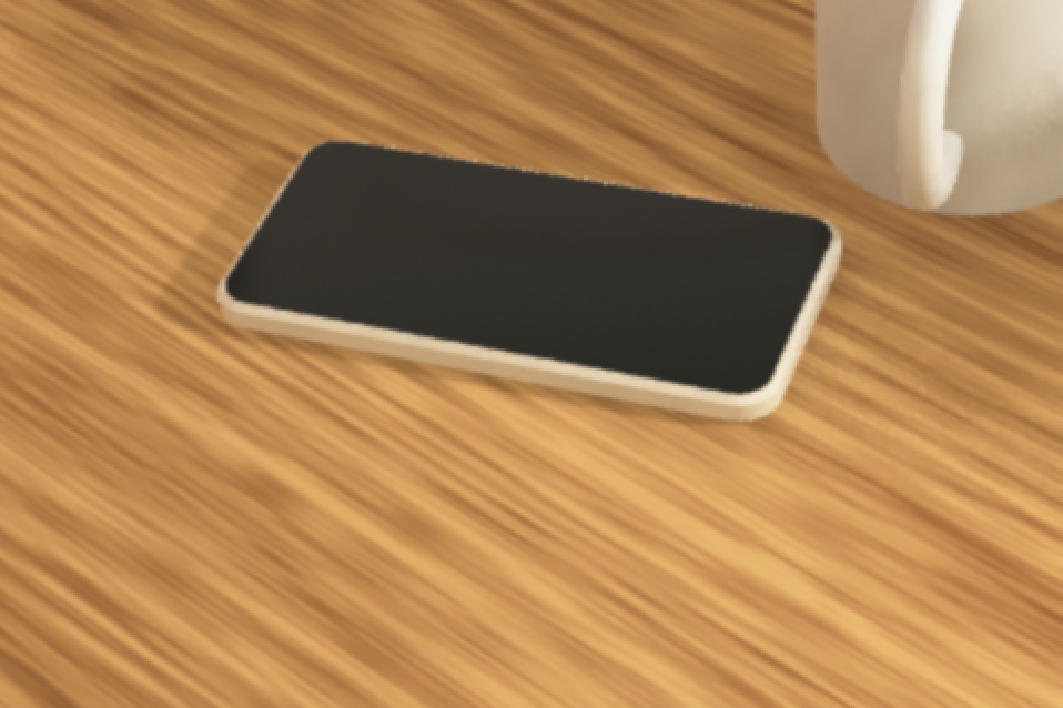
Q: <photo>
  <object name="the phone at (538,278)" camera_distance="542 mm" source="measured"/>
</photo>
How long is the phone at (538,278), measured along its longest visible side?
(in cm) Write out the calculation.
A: Distance from the camera = 54.2 cm (your figure)
Endpoints: (260, 221), (812, 326)
Apparent size = √((812 − 260)² + (326 − 221)²) = 562 px
Focal length ≈ 2790 px
True size = distance from the camera × apparent size ÷ focal length = 54.2 × 562 ÷ 2790 = 10.9 cm
